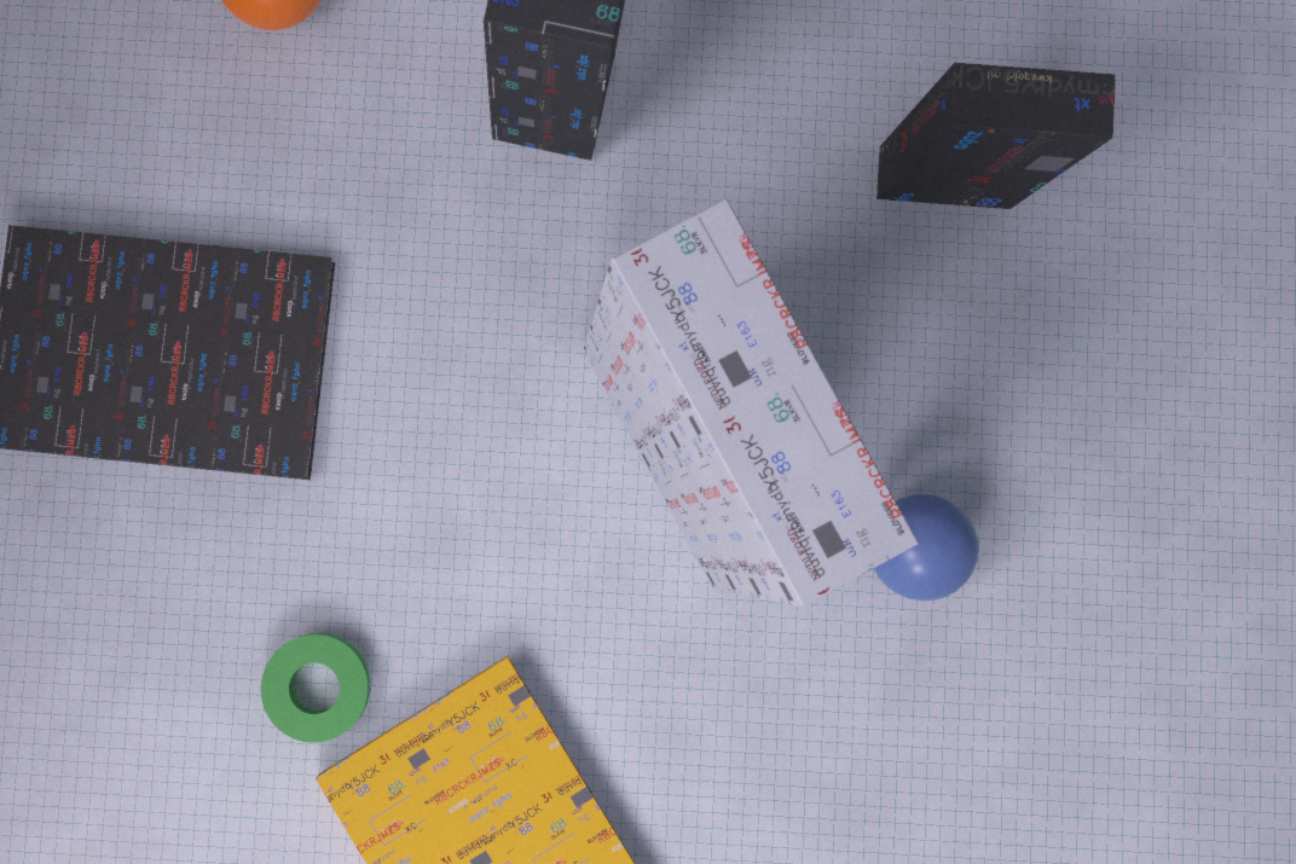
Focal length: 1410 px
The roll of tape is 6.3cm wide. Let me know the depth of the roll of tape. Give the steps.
Real size ≈ 6.3 cm (as stated)
Edges: (276, 726), (354, 648)
Size in pixels = √((354 - 276)² + (726 - 648)²) = 110 px
Distance = focal length · real size / size in pixels = 1410 · 6.3 / 110 = 80.8 cm
